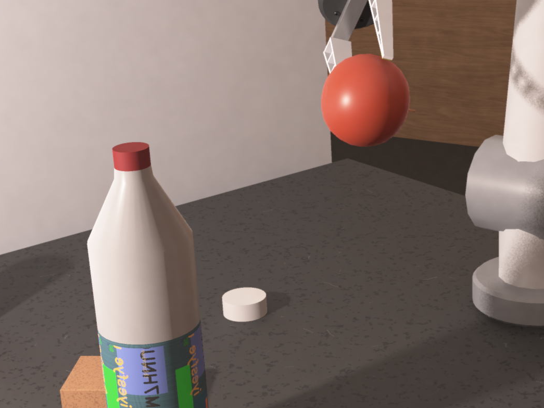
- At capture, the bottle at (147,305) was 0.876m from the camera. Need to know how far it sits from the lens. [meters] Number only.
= 0.876
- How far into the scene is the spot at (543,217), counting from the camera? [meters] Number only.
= 1.162
